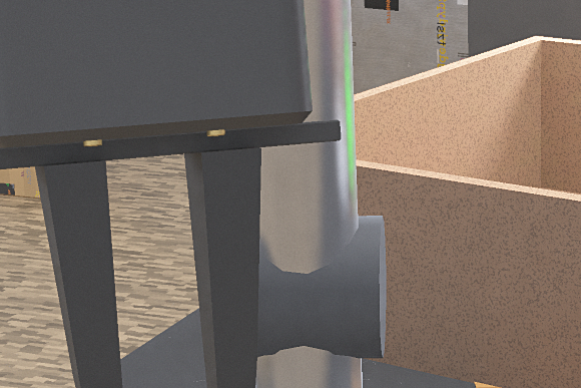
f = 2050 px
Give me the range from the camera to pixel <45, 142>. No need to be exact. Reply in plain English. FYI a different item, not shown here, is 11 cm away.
It's roughly 55 cm from the lens.
